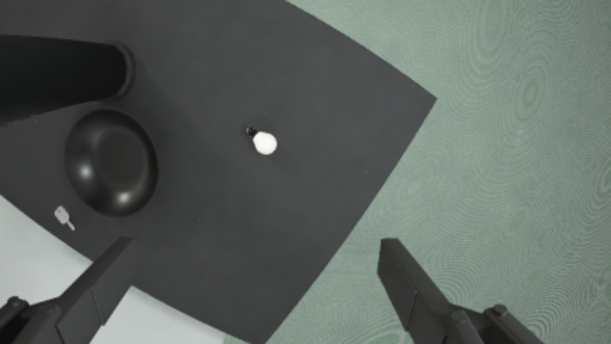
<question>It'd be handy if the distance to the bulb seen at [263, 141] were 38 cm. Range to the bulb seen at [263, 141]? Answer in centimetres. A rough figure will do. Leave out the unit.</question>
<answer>42</answer>
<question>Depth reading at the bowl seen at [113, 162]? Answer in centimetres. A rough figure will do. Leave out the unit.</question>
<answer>44</answer>
